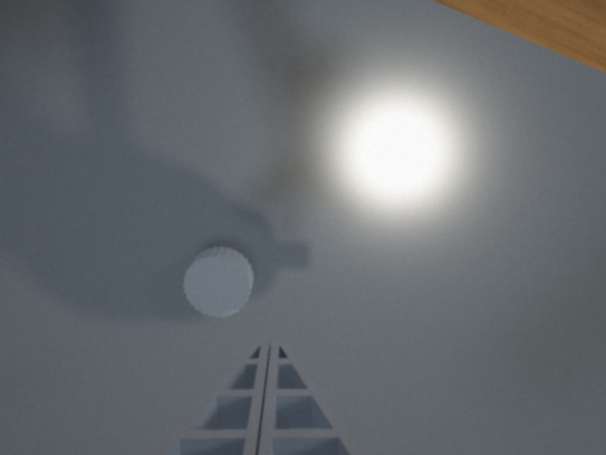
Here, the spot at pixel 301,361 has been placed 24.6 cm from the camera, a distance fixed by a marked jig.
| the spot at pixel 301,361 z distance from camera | 24.6 cm |
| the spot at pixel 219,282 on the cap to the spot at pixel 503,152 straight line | 14.6 cm |
